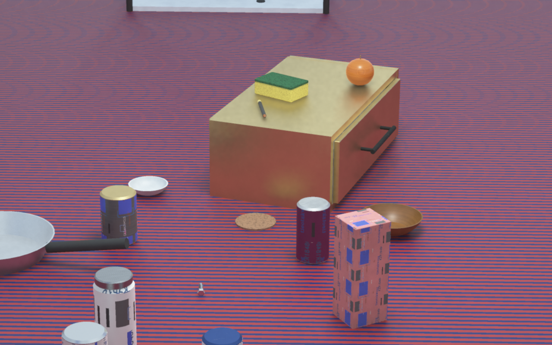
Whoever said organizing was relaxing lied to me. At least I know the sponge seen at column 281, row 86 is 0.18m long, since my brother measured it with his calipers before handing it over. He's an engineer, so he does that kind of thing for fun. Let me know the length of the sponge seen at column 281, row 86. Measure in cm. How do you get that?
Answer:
True span = 18.0 cm (as stated)
There's nothing to calculate: the length is 18.0 cm.
